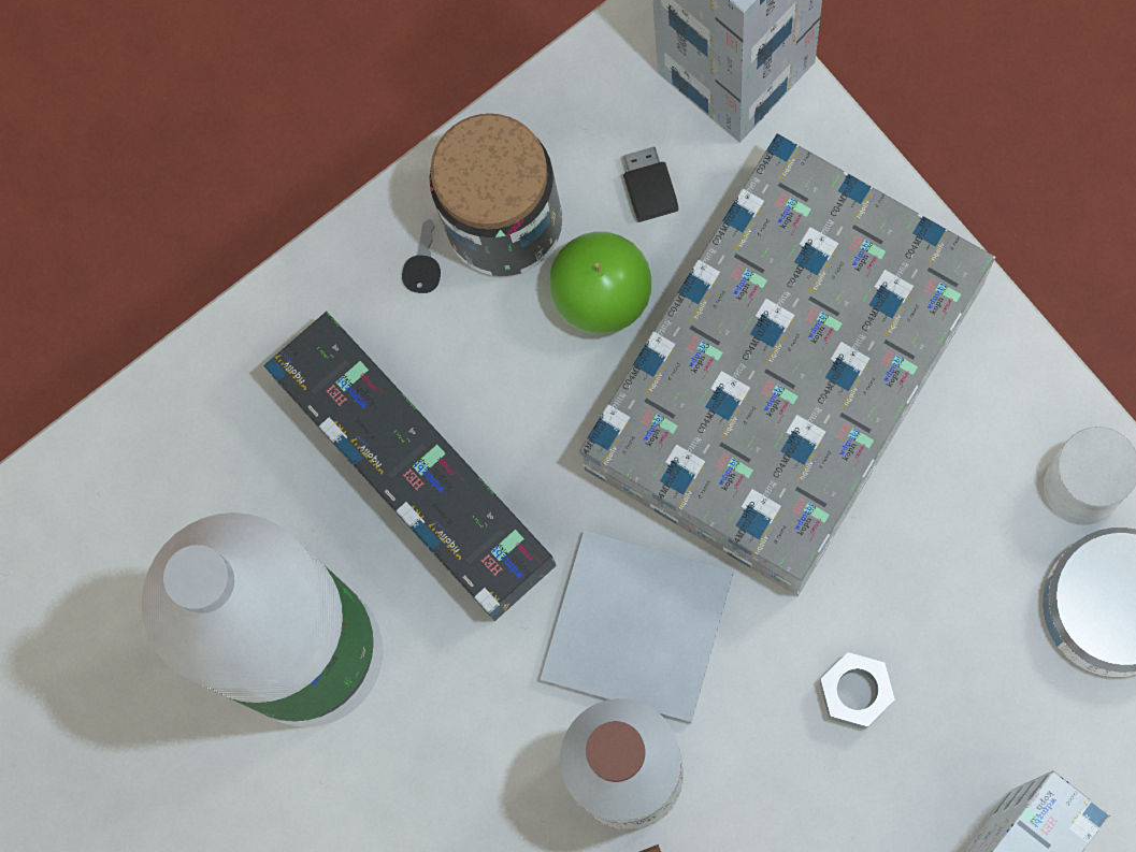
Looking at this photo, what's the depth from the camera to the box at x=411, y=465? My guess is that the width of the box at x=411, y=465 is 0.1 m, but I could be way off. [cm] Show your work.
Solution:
Real span: about 5.0 cm
Edges: (378, 494), (442, 436)
Span in pixels = sqrt((442 - 378)^2 + (494 - 436)^2) = 86 px
Focal length: about 2350 px
Distance = focal length * real span / span in pixels = 2350 * 5.0 / 86 = 136.6 cm
